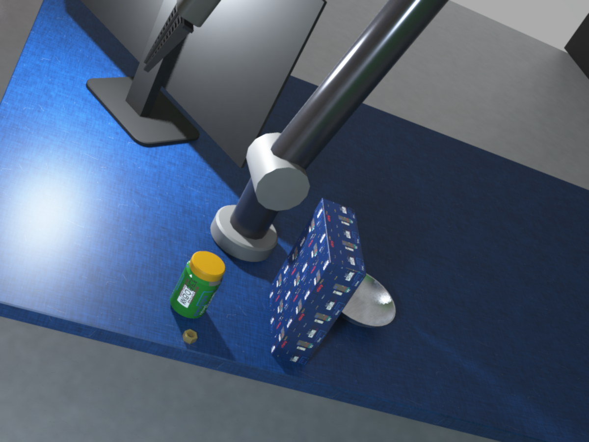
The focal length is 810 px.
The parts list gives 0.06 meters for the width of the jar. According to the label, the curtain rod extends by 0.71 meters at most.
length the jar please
0.11 meters end to end.
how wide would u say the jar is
0.06 meters, going by the figure you gave.
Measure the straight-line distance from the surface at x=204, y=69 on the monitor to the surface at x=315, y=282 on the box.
Straight line: 0.55 meters.
